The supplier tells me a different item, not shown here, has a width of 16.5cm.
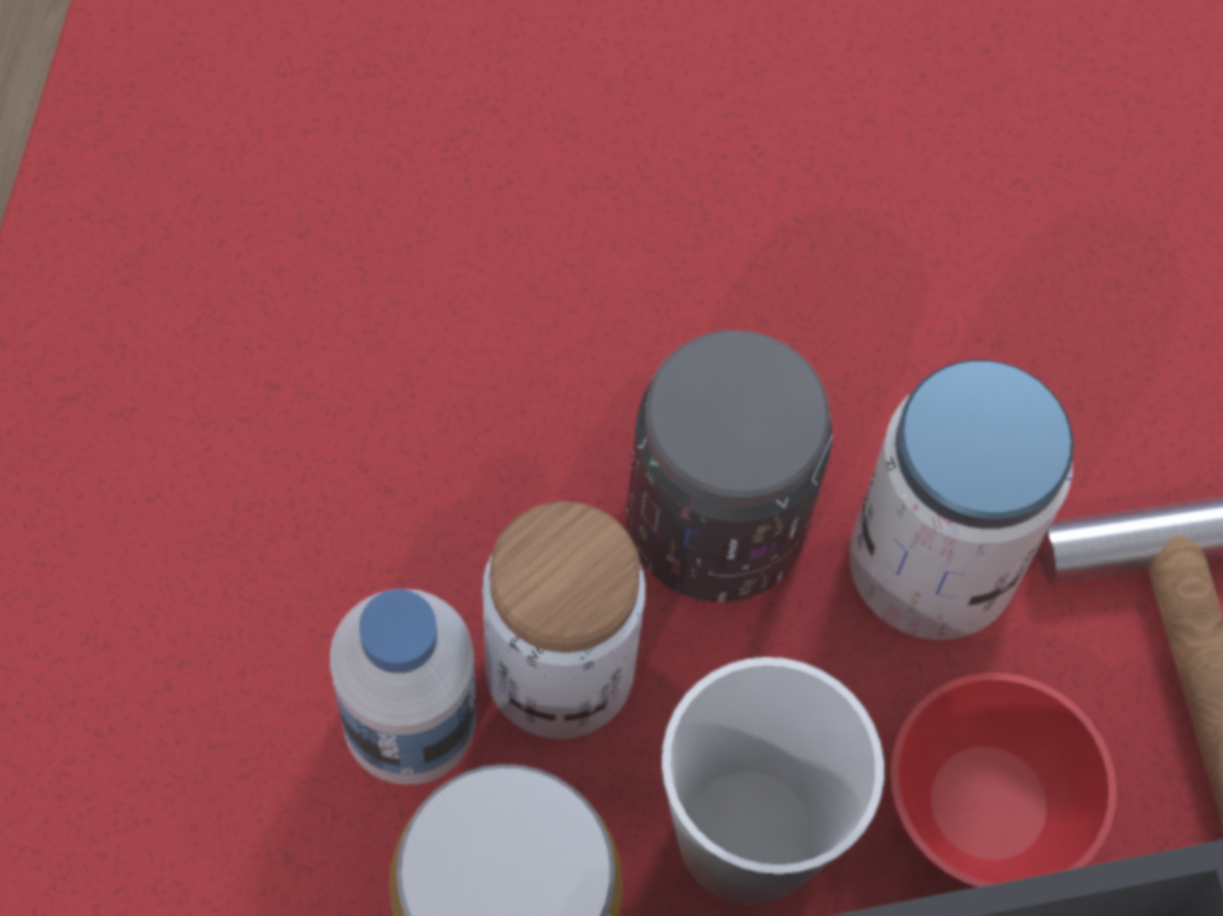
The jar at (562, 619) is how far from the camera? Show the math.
True size ≈ 6.1 cm
Opposite edges: (484, 620), (640, 620)
Size in pixels = 640 - 484 = 156 px
Focal length ≈ 2400 px
Distance from the camera = focal length × true size / size in pixels = 2400 × 6.1 / 156 = 93.8 cm
